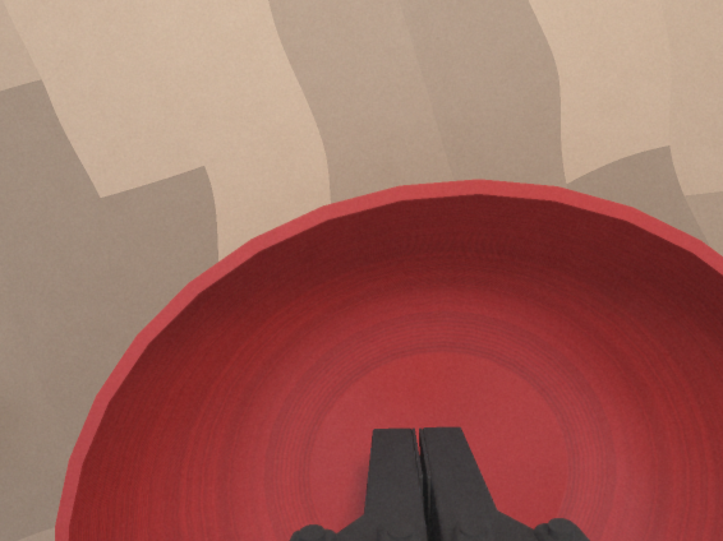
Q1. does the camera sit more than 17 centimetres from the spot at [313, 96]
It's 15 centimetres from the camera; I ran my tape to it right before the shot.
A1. No

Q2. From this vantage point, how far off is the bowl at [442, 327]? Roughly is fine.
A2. The bowl at [442, 327] sits 16 centimetres from the camera.

